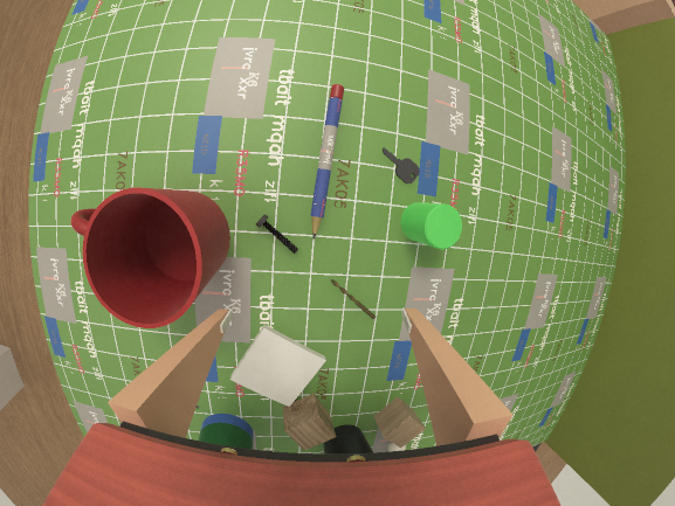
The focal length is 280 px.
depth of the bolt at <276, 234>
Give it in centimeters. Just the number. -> 22.3
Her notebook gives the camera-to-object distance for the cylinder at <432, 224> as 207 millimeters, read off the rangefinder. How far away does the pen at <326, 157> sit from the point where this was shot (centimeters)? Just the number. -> 21.6
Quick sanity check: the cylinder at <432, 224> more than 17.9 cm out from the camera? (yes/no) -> yes
